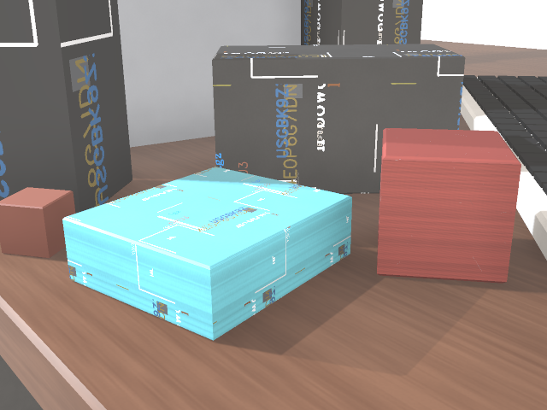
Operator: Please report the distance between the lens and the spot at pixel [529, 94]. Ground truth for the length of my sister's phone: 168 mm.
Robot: Approximately 537 mm
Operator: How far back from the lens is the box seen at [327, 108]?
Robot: Approximately 333 mm
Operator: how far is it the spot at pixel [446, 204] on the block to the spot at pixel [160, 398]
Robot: Approximately 124 mm
